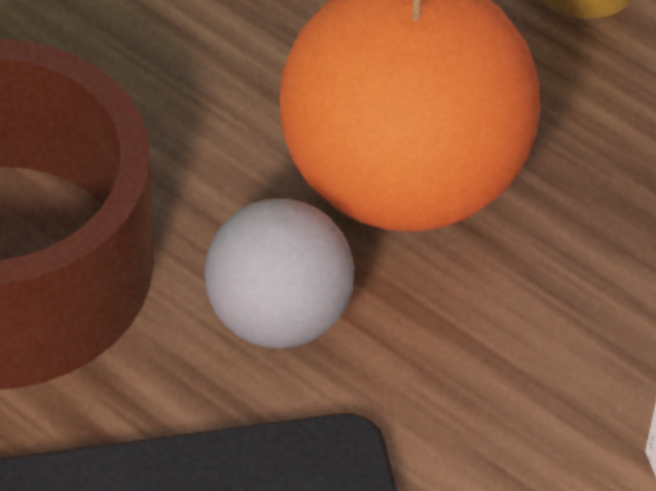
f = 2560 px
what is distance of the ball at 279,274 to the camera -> Roughly 70.8 cm.
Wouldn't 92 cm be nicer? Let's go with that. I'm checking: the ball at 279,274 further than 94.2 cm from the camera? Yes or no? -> no
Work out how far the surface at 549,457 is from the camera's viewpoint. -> 71.9 cm.
